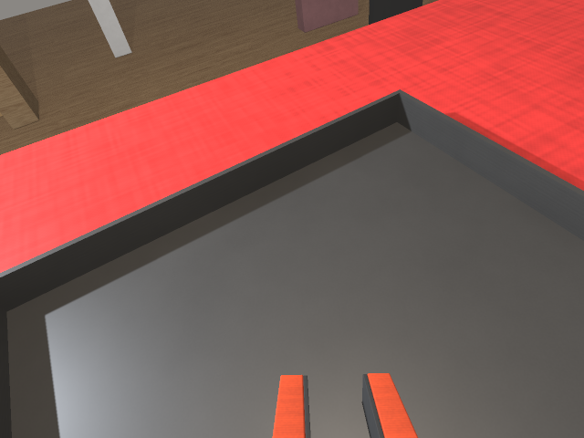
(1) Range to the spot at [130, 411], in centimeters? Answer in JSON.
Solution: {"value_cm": 15.7}
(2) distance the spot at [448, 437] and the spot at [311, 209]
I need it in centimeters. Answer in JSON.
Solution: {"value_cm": 12.7}
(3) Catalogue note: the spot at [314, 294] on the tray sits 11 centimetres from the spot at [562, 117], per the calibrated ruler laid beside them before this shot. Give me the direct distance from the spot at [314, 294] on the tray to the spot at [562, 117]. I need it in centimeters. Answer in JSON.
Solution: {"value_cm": 11}
